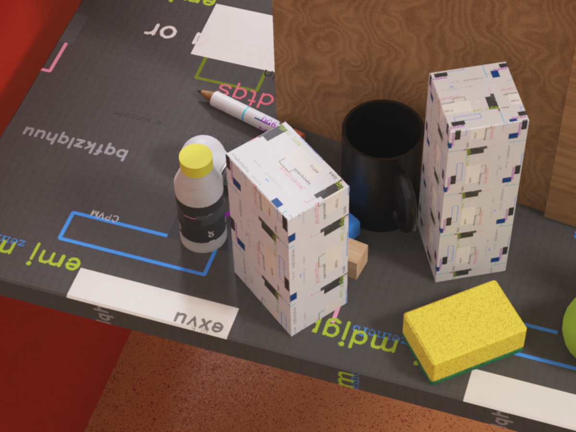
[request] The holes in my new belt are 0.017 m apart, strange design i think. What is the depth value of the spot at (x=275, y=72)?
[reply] About 1.45 m
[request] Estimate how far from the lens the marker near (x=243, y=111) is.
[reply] About 1.49 m
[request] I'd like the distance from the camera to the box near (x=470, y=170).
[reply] About 1.25 m
